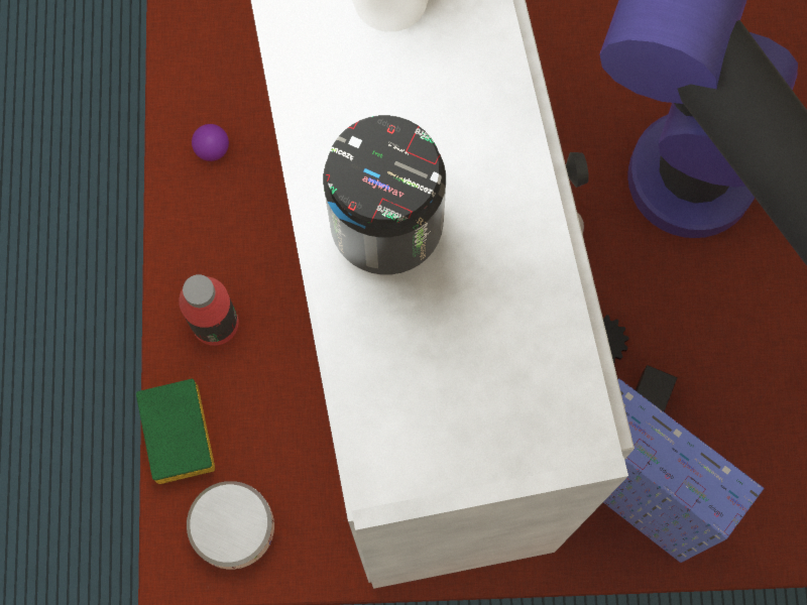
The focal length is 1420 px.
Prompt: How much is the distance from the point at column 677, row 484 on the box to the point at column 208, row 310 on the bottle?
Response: 19.1 inches

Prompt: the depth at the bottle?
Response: 55.2 inches

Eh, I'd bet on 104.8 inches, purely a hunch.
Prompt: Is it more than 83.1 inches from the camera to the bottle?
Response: No

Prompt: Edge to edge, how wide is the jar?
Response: 3 inches

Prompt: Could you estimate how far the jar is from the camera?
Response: 35.2 inches

